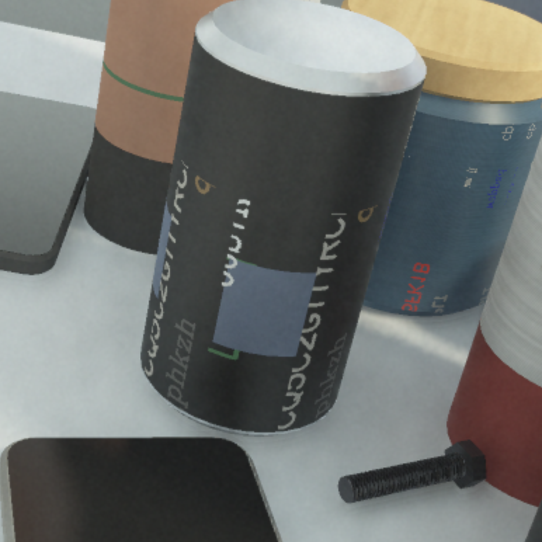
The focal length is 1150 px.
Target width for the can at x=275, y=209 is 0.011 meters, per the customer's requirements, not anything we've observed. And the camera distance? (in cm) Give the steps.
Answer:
Actual size ≈ 6.4 cm
Edges: (166, 200), (380, 236)
Size in pixels = √((380 − 166)² + (236 − 200)²) = 217 px
Distance from the camera = focal length × actual size ÷ size in pixels = 1150 × 6.4 ÷ 217 = 33.9 cm
